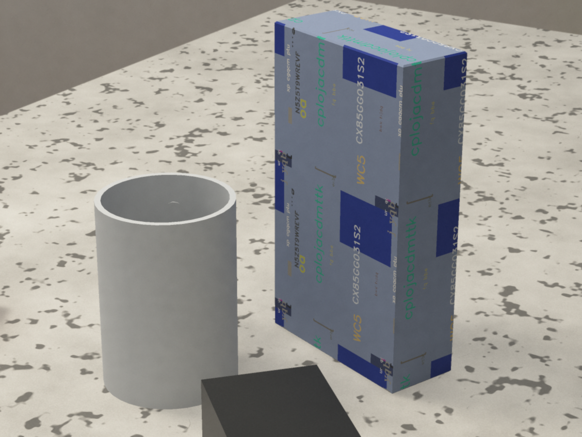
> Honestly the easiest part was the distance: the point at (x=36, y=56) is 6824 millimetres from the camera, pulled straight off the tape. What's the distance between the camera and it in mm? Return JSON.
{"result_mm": 6824}
